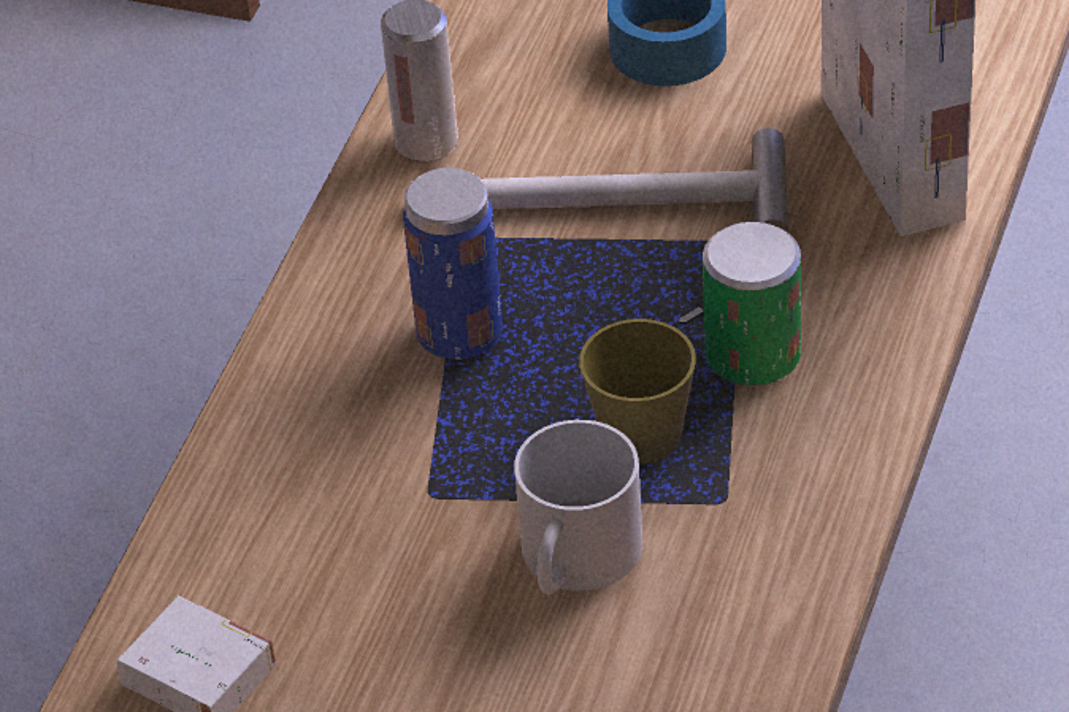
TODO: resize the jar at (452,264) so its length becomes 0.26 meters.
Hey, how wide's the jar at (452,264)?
Around 0.06 meters across.
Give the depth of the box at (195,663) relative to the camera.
2.51 meters from the camera.
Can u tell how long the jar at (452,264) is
Maybe 0.15 meters.
